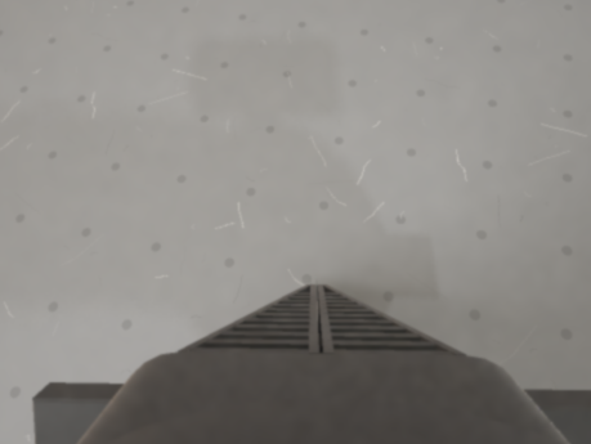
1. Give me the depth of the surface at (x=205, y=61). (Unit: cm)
20.7 cm
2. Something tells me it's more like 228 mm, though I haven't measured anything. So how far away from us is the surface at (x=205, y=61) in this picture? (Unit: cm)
20.7 cm
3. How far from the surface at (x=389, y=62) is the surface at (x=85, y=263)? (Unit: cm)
14.9 cm
